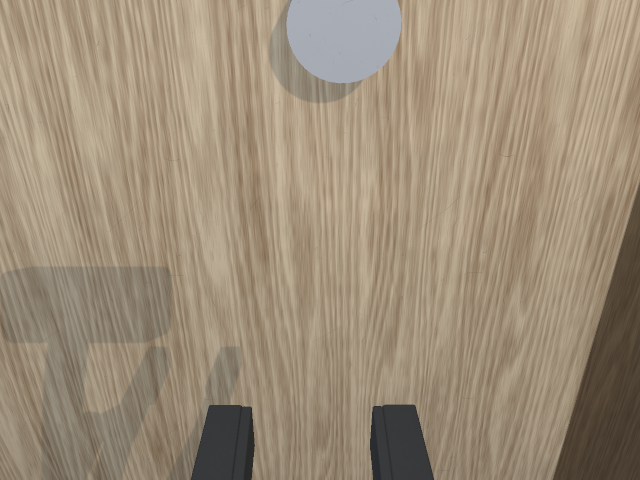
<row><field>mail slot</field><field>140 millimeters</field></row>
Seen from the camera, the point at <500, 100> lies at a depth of 368 millimeters.
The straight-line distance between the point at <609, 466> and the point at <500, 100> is 1580 millimeters.
